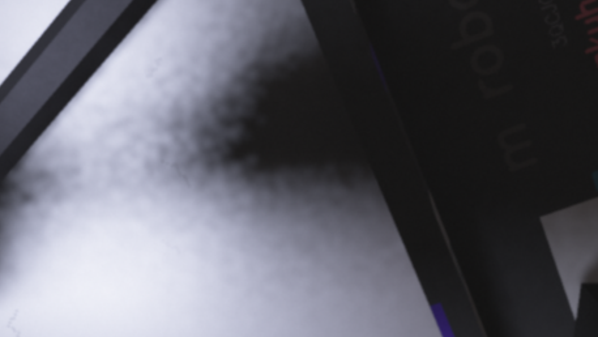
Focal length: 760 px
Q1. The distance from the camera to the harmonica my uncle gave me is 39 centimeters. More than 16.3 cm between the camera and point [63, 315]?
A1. no

